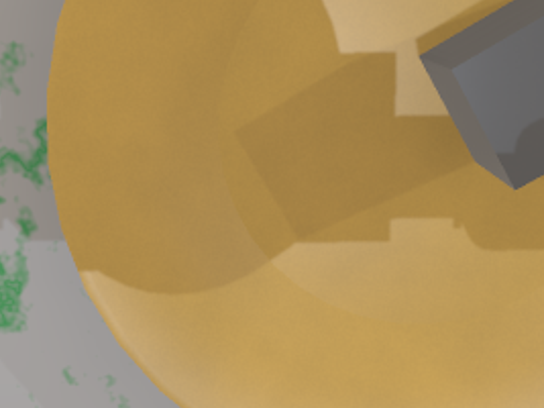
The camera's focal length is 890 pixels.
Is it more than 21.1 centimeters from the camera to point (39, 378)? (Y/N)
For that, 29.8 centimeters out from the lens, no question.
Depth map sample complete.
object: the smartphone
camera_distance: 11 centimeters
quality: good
Y
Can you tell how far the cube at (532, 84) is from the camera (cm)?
24.1
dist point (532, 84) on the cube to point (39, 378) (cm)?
18.1
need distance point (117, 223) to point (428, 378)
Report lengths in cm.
11.3
